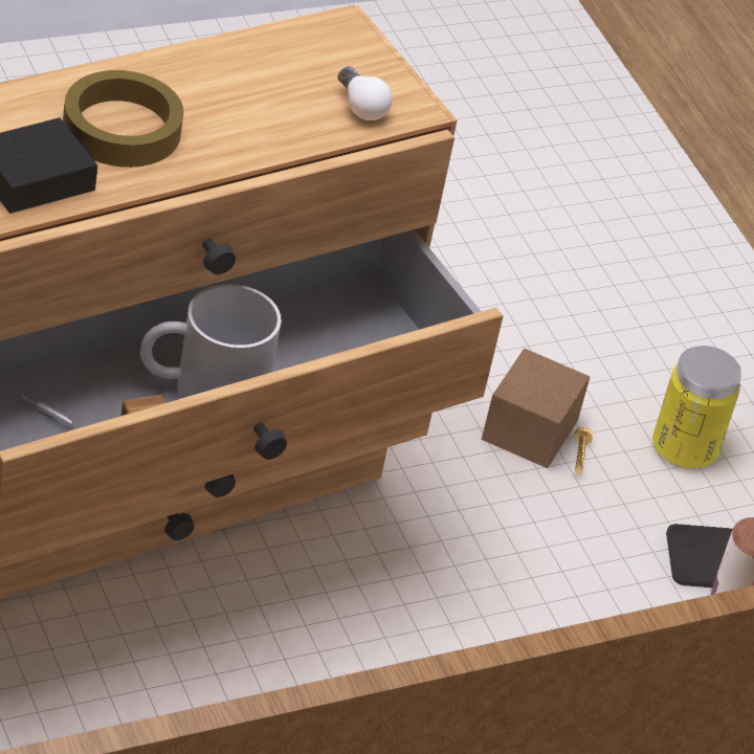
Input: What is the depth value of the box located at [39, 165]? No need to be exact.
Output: Somewhere near 2.3 metres.
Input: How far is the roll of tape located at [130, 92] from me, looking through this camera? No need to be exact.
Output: The camera is 2.4 metres from the roll of tape located at [130, 92].
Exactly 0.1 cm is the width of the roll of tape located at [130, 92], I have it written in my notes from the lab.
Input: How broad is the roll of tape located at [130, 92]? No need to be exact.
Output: 0.1 cm can't be right. It looks like about 0.1 metres.
